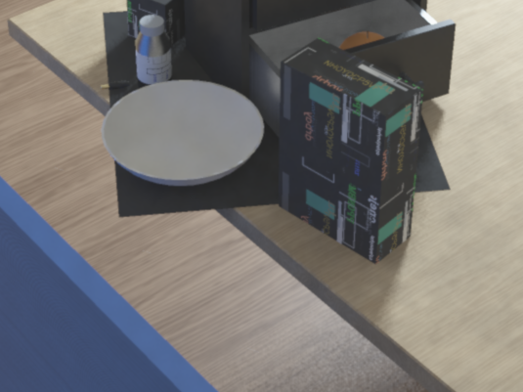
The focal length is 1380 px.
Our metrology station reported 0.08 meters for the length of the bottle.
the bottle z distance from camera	1.56 meters
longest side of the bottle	0.08 meters
